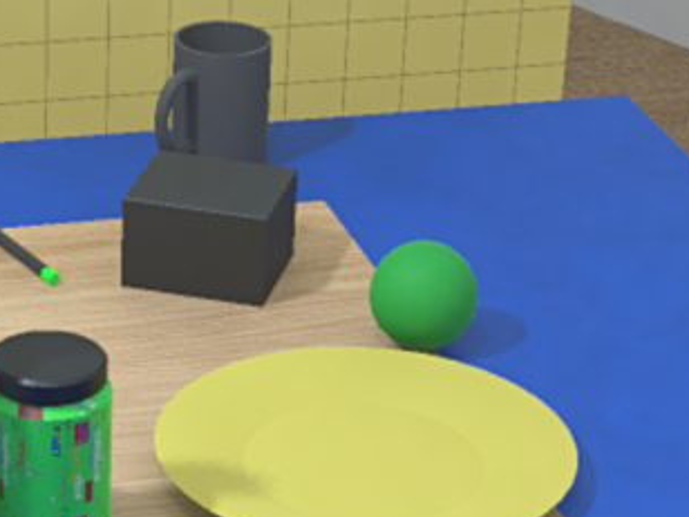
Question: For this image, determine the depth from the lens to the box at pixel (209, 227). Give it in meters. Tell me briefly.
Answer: The camera is 1.84m from the box at pixel (209, 227).

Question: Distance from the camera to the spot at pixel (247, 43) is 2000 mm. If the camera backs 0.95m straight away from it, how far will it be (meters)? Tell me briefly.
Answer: That comes to 2.95m.

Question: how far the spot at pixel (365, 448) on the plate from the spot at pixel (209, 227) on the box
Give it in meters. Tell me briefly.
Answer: 0.22m

